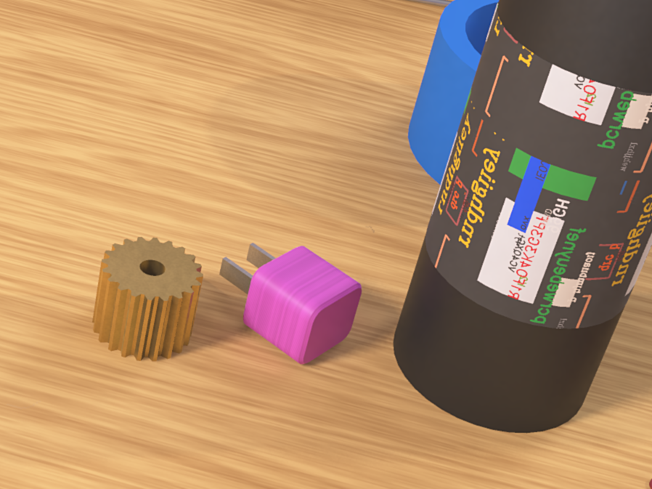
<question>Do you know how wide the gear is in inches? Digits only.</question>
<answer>1.1</answer>
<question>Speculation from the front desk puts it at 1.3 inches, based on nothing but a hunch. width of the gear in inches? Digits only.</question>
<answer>1.1</answer>
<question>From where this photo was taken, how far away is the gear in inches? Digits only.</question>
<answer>15.3</answer>
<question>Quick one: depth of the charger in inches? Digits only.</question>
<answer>15.8</answer>
